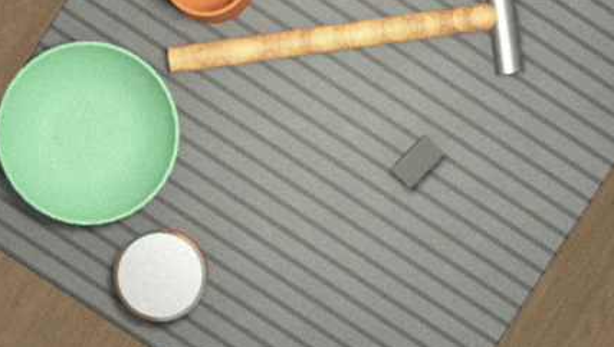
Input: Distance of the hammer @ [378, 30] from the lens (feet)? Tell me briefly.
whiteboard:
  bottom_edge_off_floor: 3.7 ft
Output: 5.7 ft.
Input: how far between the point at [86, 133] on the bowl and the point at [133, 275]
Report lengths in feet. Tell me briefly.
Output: My estimate is 0.5 ft.
